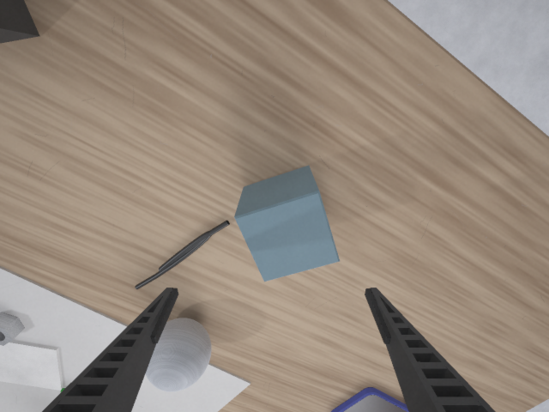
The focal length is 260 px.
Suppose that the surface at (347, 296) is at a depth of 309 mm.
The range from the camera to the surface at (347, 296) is 309 mm.
